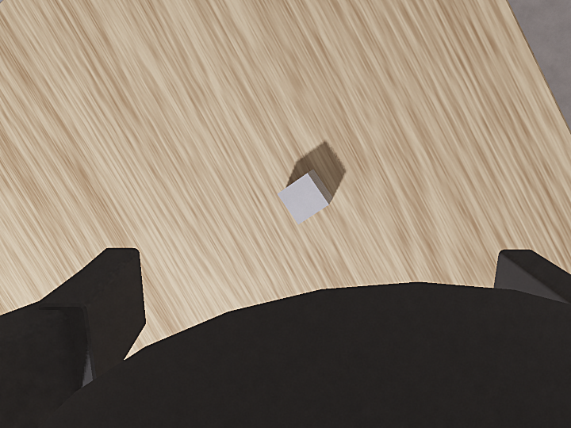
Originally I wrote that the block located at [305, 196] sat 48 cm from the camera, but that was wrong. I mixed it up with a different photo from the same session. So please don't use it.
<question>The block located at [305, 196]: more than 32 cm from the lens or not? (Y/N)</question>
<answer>Y</answer>
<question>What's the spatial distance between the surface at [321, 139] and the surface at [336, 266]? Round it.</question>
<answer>12 cm</answer>
